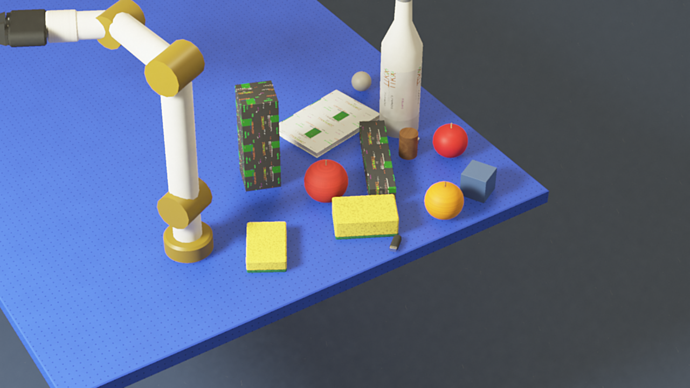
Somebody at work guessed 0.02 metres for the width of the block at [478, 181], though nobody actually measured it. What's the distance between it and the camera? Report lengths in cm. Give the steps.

Physical size ≈ 6.5 cm
Opposite edges: (461, 175), (494, 186)
Apparent size = √((494 - 461)² + (186 - 175)²) = 35 px
Focal length ≈ 1280 px
Depth = focal length · physical size / apparent size = 1280 · 6.5 / 35 = 237.7 cm
